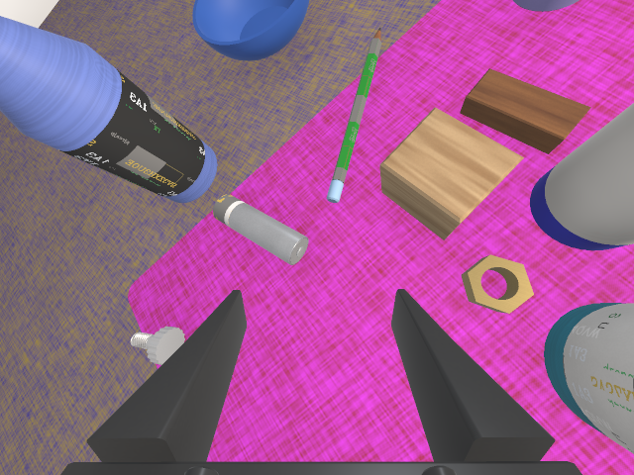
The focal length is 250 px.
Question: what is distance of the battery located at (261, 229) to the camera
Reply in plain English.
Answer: Close to 16.3 cm.

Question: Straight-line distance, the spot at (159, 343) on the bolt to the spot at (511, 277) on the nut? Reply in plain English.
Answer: Around 21.1 cm, point to point.

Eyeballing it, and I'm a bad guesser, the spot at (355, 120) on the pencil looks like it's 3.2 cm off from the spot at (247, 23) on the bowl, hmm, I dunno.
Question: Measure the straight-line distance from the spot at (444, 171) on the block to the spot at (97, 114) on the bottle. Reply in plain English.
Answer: 17.6 cm or so.

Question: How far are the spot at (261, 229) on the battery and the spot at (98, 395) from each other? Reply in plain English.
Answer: I get 18.5 cm.

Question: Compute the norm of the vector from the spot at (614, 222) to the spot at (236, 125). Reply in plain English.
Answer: About 24 cm.

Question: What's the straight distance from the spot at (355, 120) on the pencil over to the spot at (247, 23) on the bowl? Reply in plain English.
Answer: Close to 16.2 cm.

